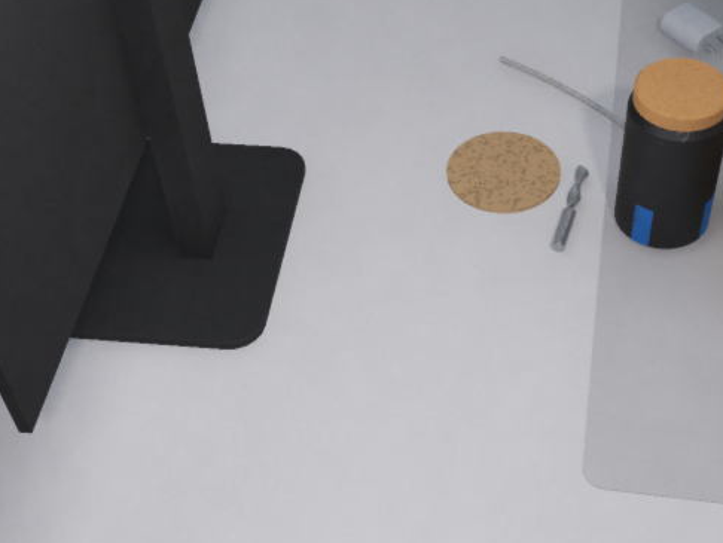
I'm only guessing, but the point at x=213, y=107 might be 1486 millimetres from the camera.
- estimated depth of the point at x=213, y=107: 1111 millimetres.
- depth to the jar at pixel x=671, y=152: 875 millimetres.
